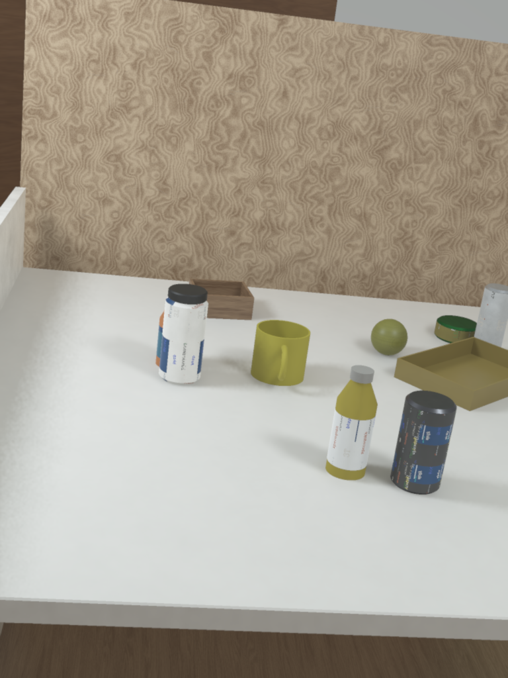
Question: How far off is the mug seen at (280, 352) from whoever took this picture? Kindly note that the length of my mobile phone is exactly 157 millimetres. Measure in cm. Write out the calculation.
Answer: Physical span ≈ 8.7 cm
Opposite edges: (253, 349), (306, 356)
Span in the image = √((306 − 253)² + (356 − 349)²) = 53 px
Focal length ≈ 910 px
Depth = focal length × physical span ÷ span in the image = 910 × 8.7 ÷ 53 = 149.4 cm
